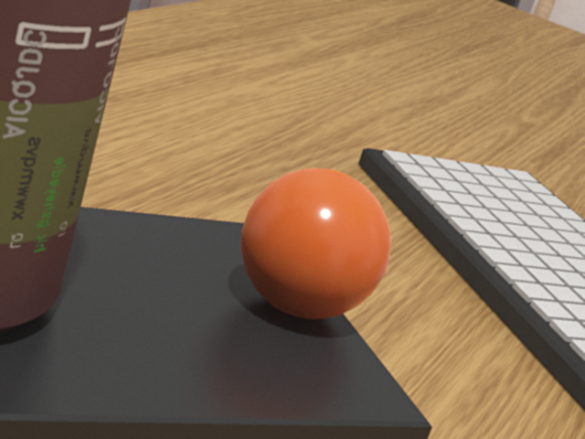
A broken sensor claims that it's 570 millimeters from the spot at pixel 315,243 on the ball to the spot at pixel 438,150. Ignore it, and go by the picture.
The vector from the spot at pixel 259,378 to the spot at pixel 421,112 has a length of 657 millimeters.
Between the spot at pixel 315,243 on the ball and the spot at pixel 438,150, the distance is 555 millimeters.
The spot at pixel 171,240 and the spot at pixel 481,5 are 1155 millimeters apart.
